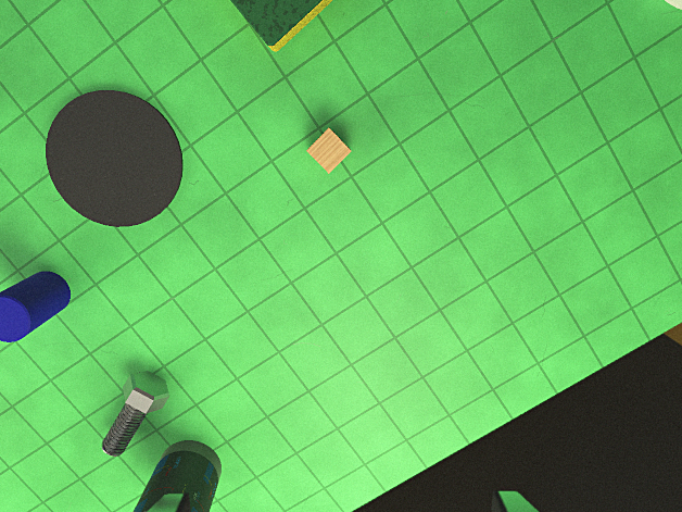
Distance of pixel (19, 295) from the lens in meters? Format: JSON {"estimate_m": 0.367}
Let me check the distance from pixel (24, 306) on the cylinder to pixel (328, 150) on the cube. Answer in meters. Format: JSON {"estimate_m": 0.236}
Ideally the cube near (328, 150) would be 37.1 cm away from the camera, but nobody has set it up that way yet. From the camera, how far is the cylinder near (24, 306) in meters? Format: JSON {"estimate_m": 0.363}
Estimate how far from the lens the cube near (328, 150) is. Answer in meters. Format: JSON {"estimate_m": 0.374}
